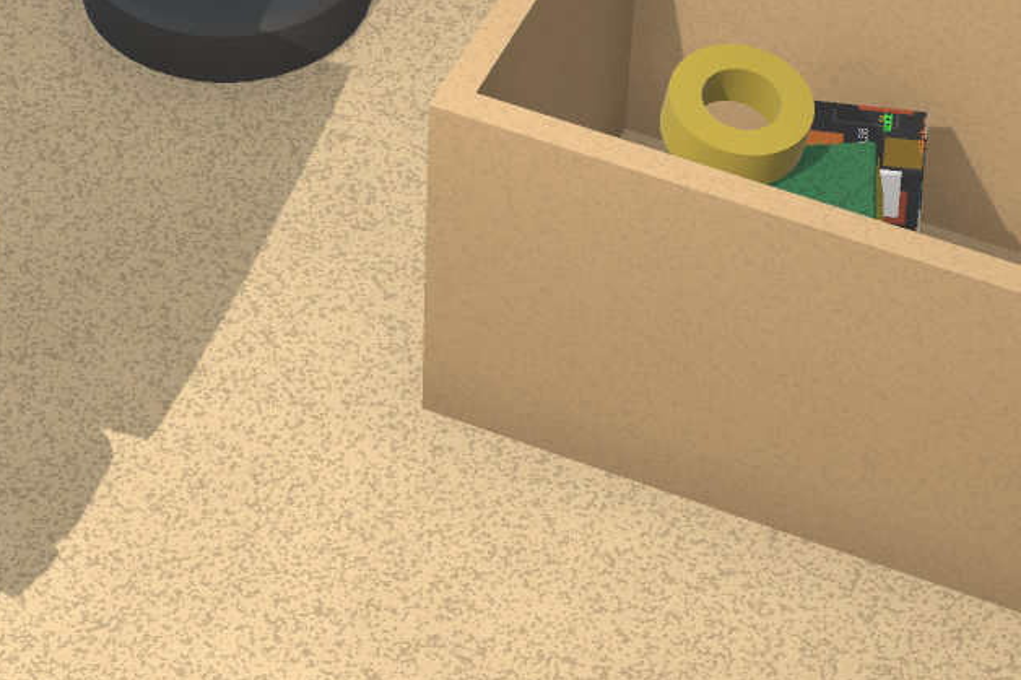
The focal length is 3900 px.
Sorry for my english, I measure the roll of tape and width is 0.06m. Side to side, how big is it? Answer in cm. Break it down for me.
True span = 6.0 cm, as given
There's nothing to calculate: the width is 6.0 cm.
